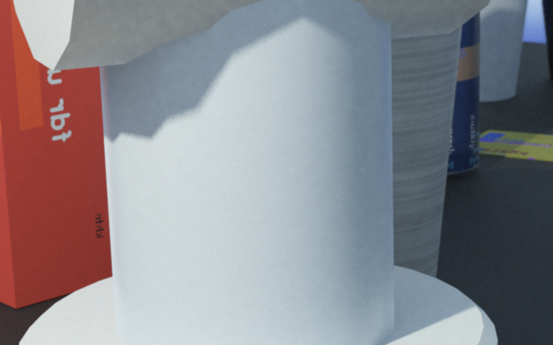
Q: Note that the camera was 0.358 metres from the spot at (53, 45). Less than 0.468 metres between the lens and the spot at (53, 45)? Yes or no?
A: yes
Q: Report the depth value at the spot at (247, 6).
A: 0.35 metres
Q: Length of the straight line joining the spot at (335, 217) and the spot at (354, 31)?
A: 0.049 metres
